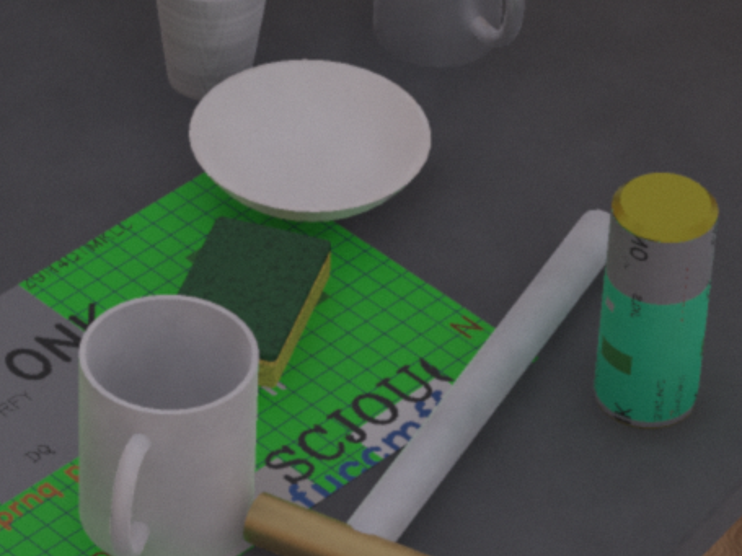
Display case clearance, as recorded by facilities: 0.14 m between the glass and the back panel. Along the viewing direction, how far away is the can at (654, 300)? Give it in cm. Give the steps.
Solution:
Real span ≈ 5.1 cm
Opposite edges: (604, 295), (706, 306)
Span in the image = √((706 − 604)² + (306 − 295)²) = 103 px
Focal length ≈ 4730 px
Distance = focal length × real span ÷ span in the image = 4730 × 5.1 ÷ 103 = 234.2 cm
